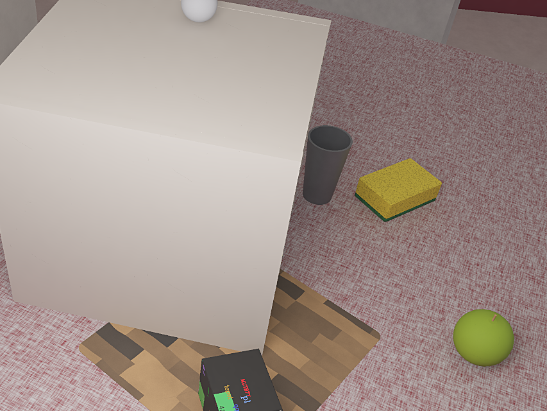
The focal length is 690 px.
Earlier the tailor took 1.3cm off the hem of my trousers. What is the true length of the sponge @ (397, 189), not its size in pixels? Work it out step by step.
Distance from the camera ≈ 106.0 cm
Edge pixels: (363, 203), (431, 174)
Span in pixels = √((431 − 363)² + (203 − 174)²) = 74 px
Physical span = distance from the camera × span in pixels ÷ focal length = 106.0 × 74 ÷ 690 = 11.4 cm
